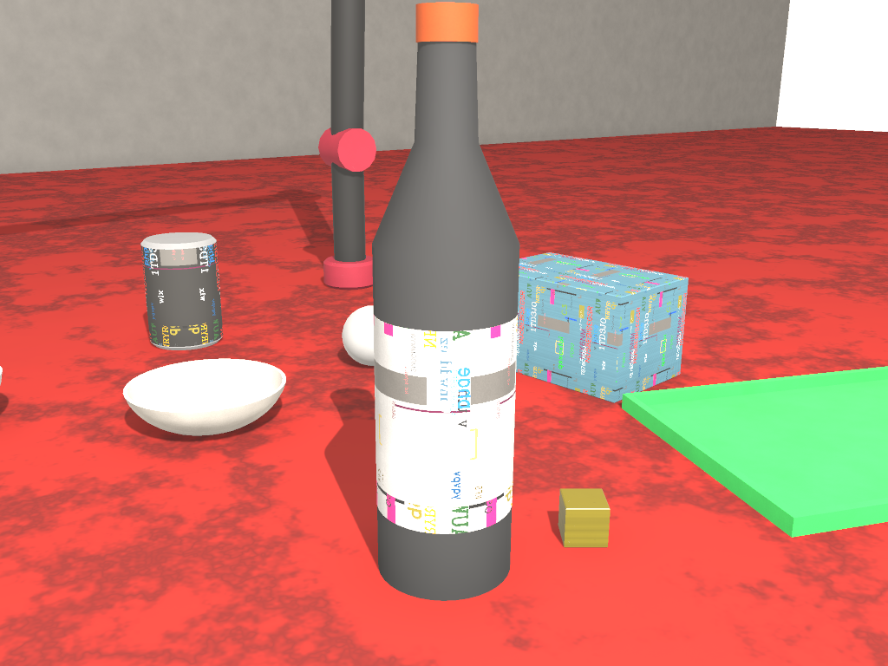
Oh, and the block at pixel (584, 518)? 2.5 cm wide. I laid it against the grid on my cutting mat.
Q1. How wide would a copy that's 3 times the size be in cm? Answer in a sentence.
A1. It works out to 7.5 cm.

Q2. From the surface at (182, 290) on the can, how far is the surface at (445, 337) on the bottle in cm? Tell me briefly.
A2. 43.6 cm

